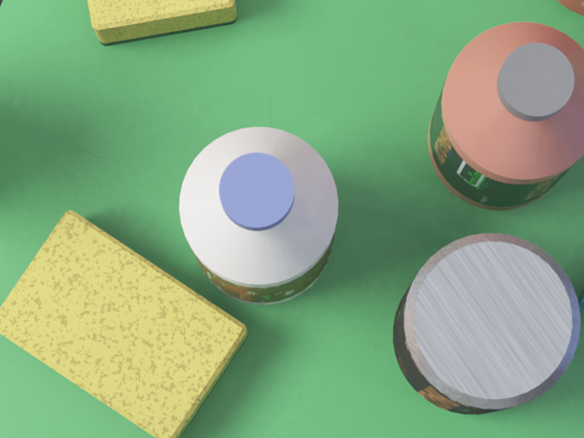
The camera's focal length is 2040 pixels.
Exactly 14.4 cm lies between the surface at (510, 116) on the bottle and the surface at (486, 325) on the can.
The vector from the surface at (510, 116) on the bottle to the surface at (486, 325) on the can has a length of 14.4 cm.
